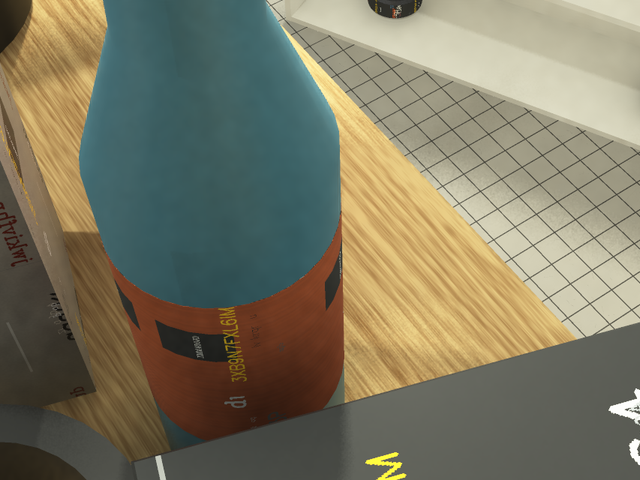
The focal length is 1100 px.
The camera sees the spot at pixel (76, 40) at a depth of 46.9 centimeters.
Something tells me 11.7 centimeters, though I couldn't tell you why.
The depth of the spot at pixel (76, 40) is 46.9 centimeters.
